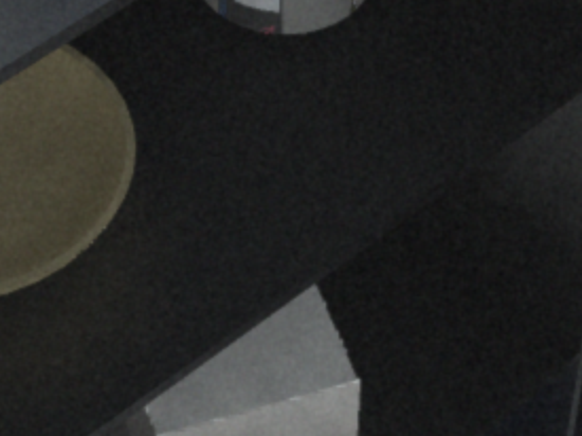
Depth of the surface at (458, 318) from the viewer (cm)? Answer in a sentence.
In camera coordinates, the surface at (458, 318) has a depth of 109.5 centimeters.

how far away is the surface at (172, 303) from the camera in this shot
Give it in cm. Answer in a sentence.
The camera sees the surface at (172, 303) at a depth of 86.4 centimeters.

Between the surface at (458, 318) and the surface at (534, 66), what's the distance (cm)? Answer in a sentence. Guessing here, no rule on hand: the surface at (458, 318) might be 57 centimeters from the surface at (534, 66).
The segment joining the surface at (458, 318) and the surface at (534, 66) has a length of 19 centimeters.

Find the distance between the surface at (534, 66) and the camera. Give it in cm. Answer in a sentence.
In camera coordinates, the surface at (534, 66) has a depth of 93.2 centimeters.

